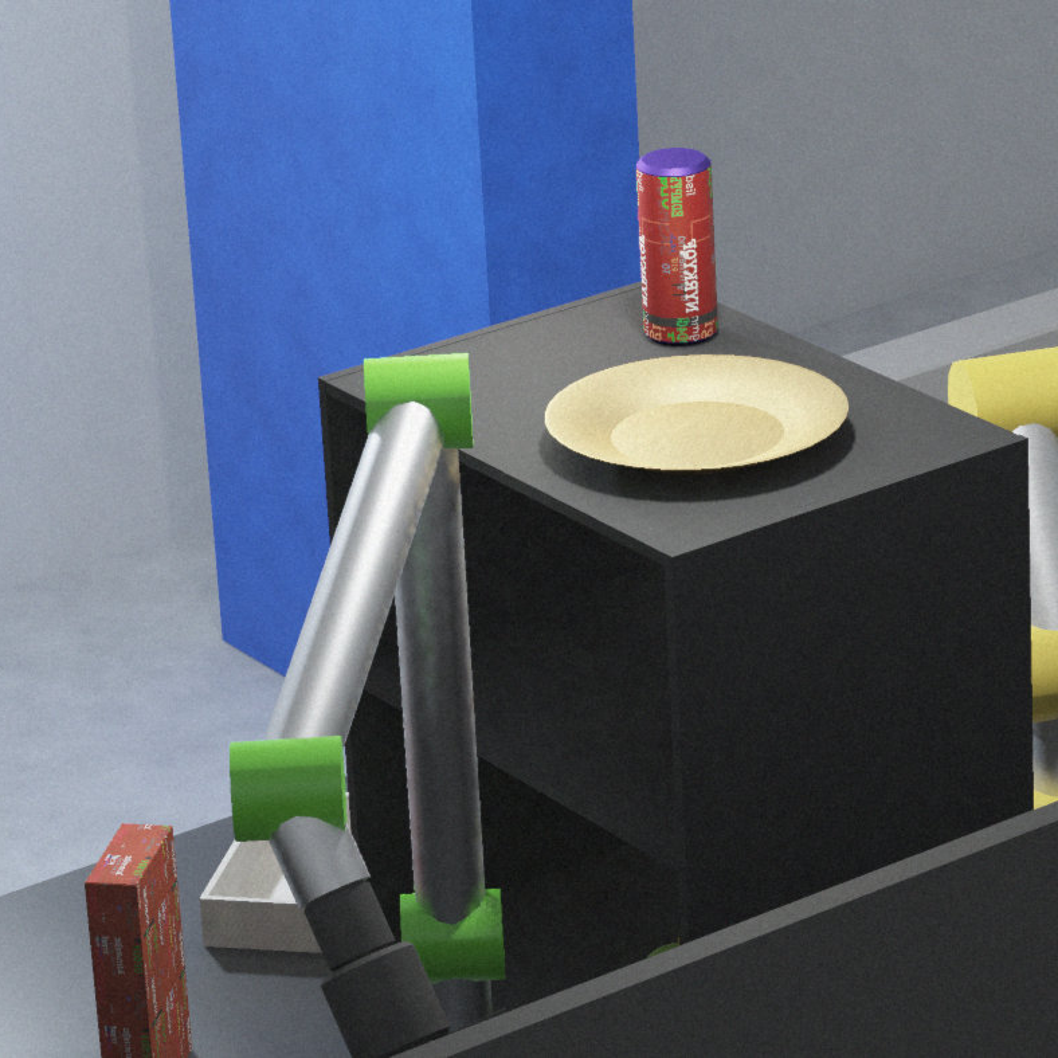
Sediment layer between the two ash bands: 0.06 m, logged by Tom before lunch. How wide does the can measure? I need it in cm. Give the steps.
Depth ≈ 369.4 cm
Endpoints: (641, 248), (713, 245)
Size in pixels = √((713 − 641)² + (248 − 245)²) = 72 px
Focal length ≈ 5220 px
True size = depth × size in pixels / focal length = 369.4 × 72 / 5220 = 5.1 cm
